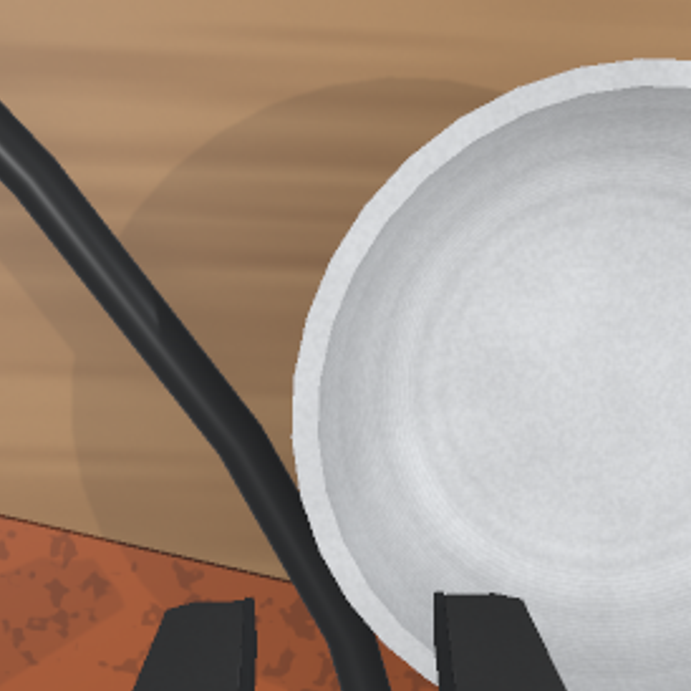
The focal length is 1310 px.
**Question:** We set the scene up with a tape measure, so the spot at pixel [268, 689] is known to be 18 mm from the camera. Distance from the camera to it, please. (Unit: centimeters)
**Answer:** Roughly 17.9 centimetres. The 18 mm figure must have the wrong number or unit.

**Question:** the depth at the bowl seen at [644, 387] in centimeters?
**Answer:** 16.8 centimetres

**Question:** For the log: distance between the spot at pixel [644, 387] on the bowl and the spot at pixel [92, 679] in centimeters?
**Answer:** 8.3 centimetres

